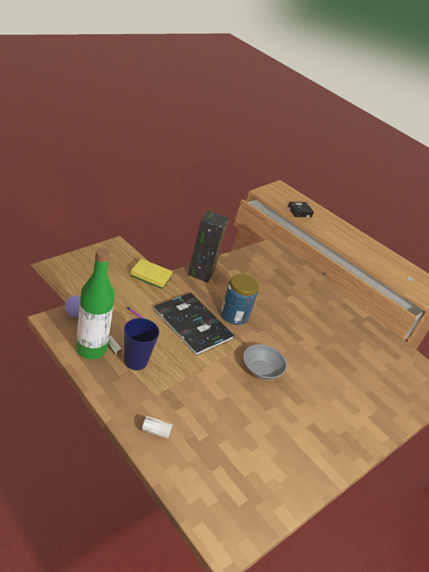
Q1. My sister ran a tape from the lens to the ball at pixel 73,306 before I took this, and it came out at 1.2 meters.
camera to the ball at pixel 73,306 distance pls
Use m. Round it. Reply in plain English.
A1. The stated value is 1.2 meters.

